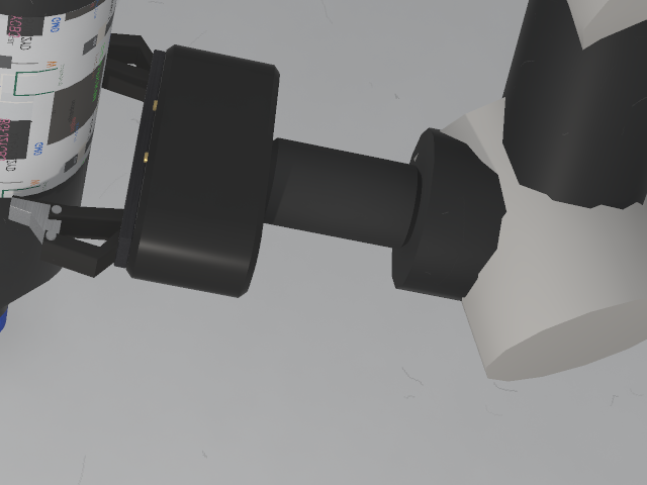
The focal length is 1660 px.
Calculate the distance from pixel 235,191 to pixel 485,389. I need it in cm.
I get 23.9 centimeters.
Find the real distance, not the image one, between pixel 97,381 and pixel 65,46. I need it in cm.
Around 27.2 centimeters, point to point.
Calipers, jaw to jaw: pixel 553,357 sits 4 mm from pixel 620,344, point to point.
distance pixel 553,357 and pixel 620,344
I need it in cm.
4 mm can't be right. It looks like about 4 centimeters.
